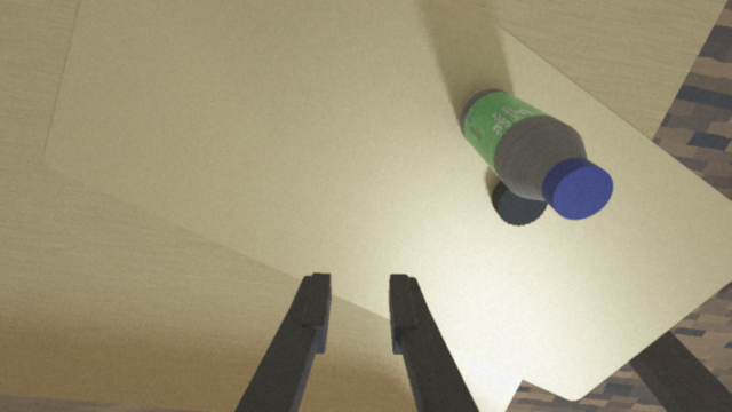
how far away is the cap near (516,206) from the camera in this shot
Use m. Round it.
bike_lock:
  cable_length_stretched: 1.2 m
0.34 m
